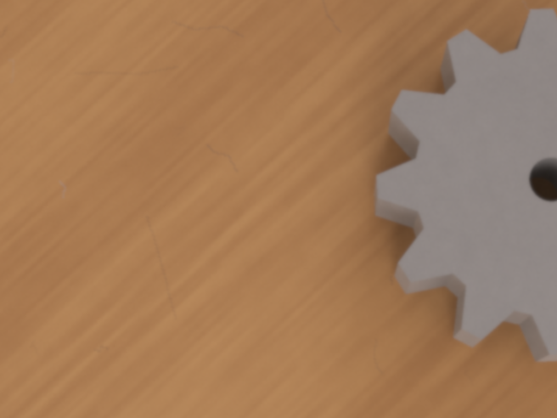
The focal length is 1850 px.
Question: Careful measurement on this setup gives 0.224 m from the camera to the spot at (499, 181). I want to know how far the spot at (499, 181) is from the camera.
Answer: 0.224 m.

